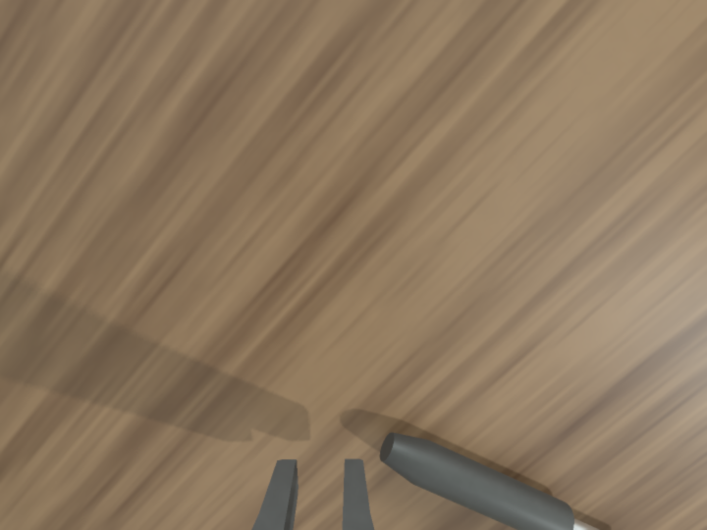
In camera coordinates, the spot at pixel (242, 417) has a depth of 8.9 cm.
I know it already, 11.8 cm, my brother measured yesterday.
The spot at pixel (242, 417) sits 11.8 cm from the camera.
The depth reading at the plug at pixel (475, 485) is 11.3 cm.
